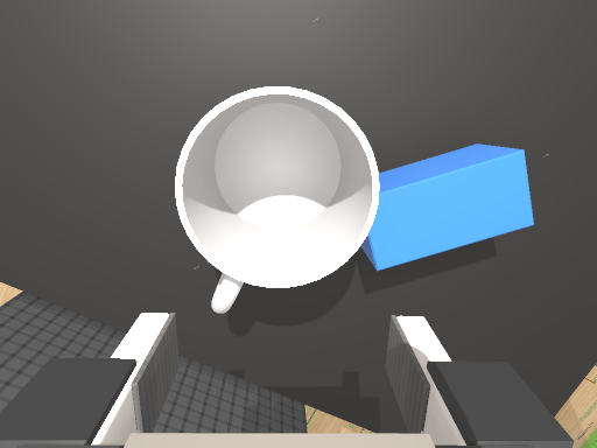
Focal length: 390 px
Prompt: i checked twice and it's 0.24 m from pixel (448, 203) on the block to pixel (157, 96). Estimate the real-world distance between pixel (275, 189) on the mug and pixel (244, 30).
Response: 0.127 m

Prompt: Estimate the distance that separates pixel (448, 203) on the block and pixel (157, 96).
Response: 0.24 m

